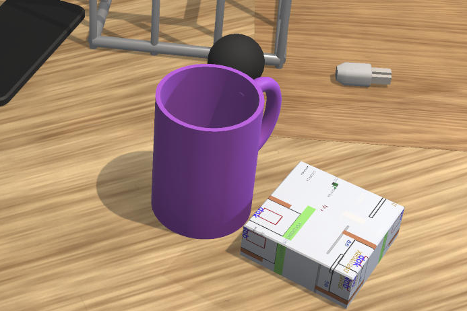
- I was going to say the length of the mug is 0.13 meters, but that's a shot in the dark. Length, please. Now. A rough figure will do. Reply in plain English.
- About 0.11 meters.
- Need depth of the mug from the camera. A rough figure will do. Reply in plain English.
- Close to 0.62 meters.
